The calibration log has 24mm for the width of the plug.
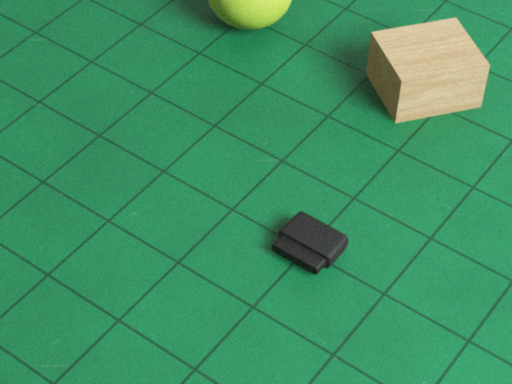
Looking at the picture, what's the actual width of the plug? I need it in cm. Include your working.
Real span = 2.4 cm (your figure)
There's nothing to calculate: the width is 2.4 cm.
